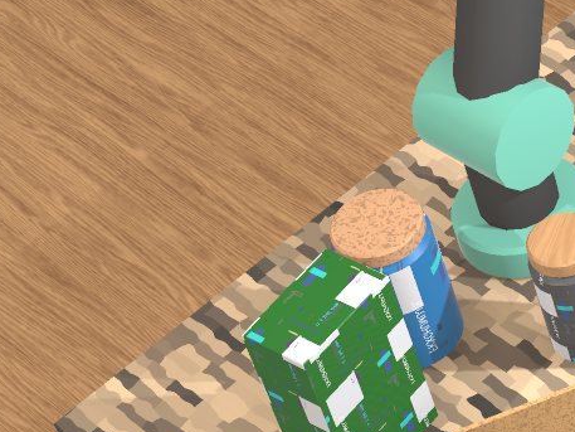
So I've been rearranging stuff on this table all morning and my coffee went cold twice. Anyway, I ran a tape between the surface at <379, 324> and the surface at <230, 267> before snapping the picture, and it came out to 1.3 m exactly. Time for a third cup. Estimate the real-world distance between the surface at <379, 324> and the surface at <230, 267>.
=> 1.3 m
